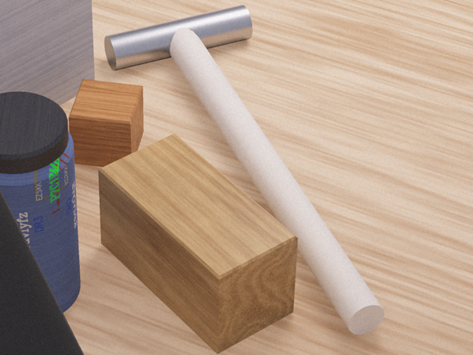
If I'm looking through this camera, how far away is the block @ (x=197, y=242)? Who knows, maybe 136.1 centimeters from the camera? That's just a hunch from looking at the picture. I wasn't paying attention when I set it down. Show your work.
Actual size ≈ 9.0 cm
Edge pixels: (149, 289), (242, 191)
Size in the image = √((242 − 149)² + (289 − 191)²) = 135 px
Focal length ≈ 1730 px
Depth = focal length × actual size / size in the image = 1730 × 9.0 / 135 = 115.3 cm
